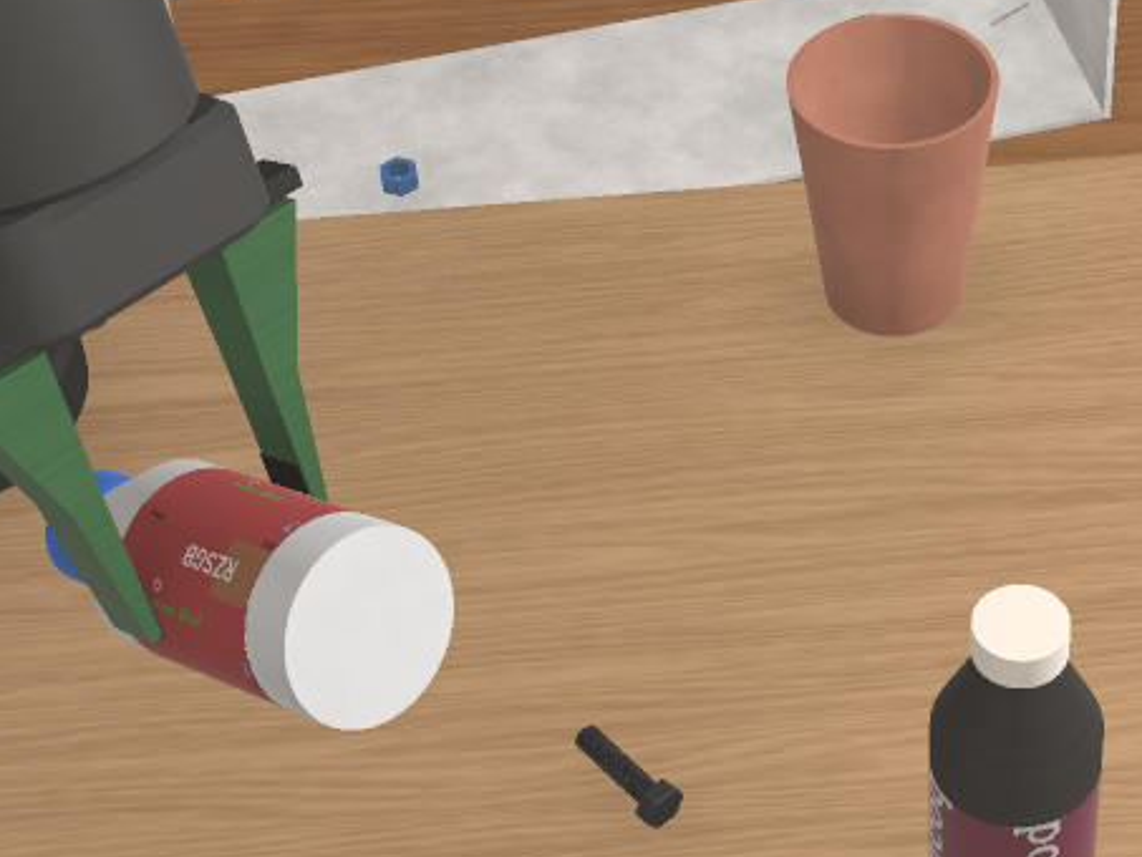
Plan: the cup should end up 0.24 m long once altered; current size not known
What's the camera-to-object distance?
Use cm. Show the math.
Physical size ≈ 13.3 cm
Edges: (892, 13), (892, 336)
Size in pixels = 336 − 13 = 323 px
Focal length ≈ 2770 px
Distance = focal length × physical size / size in pixels = 2770 × 13.3 / 323 = 114.1 cm
